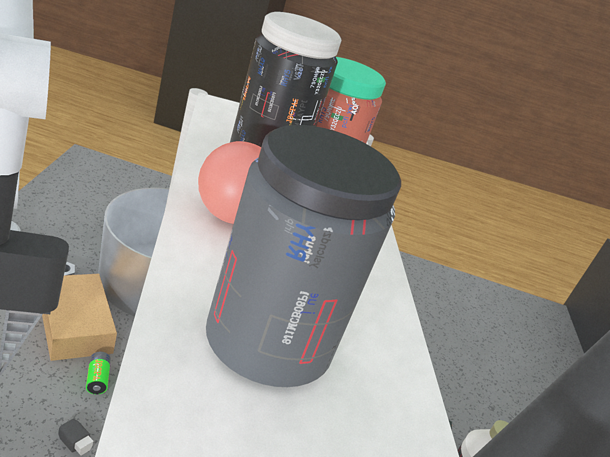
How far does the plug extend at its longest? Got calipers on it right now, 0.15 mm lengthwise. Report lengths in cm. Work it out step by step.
0.15 mm can't be right, so I'll go by the picture.
Distance ≈ 71.4 cm
Edge pixels: (63, 423), (87, 451)
Size in the image = √((87 - 63)² + (451 - 423)²) = 37 px
Focal length ≈ 620 px
Physical size = distance × size in the image / focal length = 71.4 × 37 / 620 = 4.3 cm
